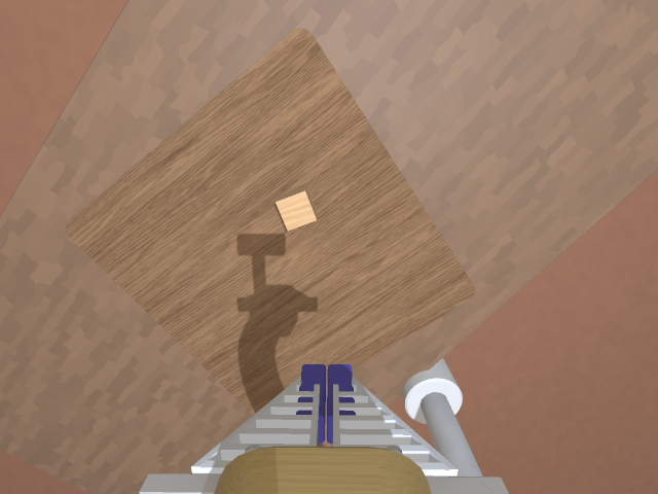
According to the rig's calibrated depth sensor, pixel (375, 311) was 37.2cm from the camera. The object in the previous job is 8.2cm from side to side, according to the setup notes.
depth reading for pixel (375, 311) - 37.2cm.
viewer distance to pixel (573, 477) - 144.5cm.
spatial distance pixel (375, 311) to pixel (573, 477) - 170.9cm.
